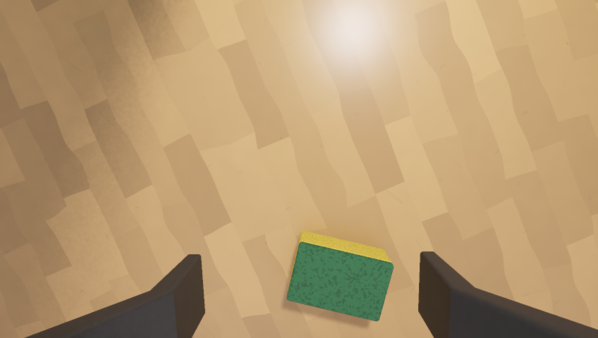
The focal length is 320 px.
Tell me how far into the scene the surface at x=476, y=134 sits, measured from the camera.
31.9 cm
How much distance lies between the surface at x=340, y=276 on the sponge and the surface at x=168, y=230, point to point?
18.7 cm
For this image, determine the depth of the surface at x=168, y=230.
34.6 cm
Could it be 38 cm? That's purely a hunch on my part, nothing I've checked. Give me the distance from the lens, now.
34.6 cm
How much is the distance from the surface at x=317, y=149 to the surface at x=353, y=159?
3.8 cm
